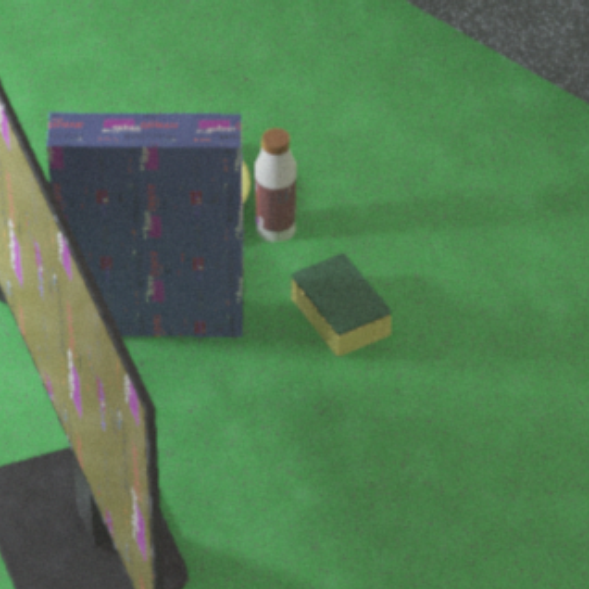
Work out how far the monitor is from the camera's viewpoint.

2.74 metres

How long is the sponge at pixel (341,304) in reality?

0.11 metres

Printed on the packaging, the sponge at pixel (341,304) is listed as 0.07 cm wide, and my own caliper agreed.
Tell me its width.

0.07 cm can't be right. It looks like about 0.07 metres.

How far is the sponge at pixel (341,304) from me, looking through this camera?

3.18 metres

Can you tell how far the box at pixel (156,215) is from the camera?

3.06 metres

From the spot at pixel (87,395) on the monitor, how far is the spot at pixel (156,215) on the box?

0.38 metres

